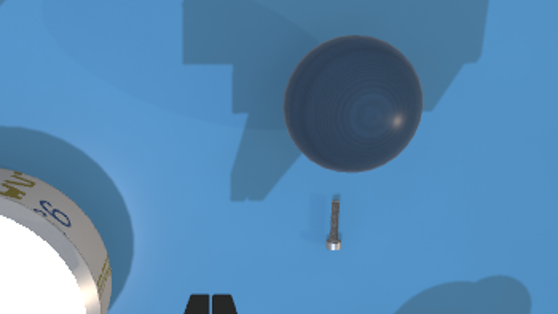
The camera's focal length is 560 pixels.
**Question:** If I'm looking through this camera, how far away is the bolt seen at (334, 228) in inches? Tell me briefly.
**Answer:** Close to 8.2 inches.

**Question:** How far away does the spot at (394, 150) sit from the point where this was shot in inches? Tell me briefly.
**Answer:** Roughly 6.7 inches from the viewpoint.

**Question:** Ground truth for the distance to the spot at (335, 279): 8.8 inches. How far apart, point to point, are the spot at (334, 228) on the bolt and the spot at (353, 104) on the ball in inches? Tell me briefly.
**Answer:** It comes to 2.6 inches.

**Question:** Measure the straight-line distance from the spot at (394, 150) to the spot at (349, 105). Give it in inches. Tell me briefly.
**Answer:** Straight line: 0.9 inches.

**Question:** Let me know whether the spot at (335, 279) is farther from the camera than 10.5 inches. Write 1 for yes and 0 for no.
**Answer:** 0

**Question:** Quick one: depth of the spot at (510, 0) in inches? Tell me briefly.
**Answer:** That's 8.2 inches.

